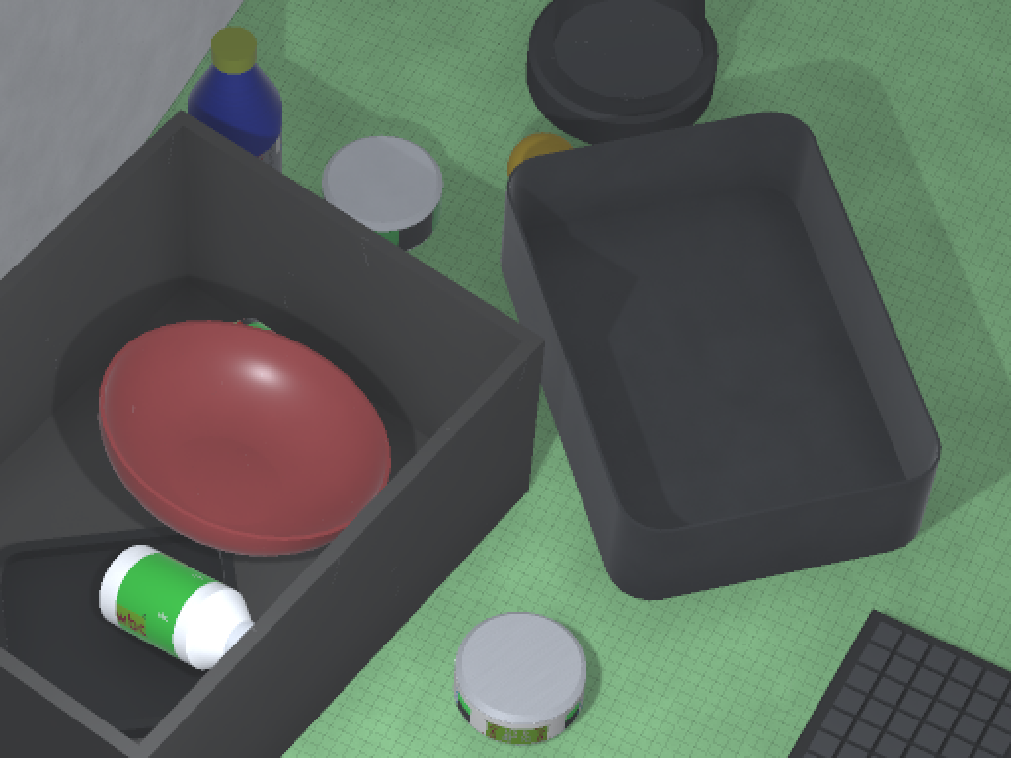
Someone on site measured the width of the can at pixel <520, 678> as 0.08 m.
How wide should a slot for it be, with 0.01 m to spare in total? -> 0.09 m
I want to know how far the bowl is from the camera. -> 2.24 m
